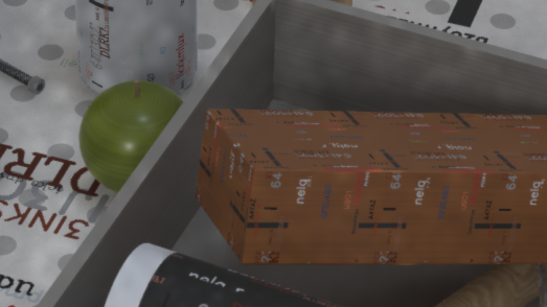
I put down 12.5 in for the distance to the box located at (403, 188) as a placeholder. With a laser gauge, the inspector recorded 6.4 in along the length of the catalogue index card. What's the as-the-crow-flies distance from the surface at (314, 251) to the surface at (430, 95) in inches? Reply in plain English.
Straight-line distance, the surface at (314, 251) to the surface at (430, 95): 7.3 in.
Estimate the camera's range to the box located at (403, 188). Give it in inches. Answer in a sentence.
Along the camera's viewing axis, the box located at (403, 188) is 42.5 in out.
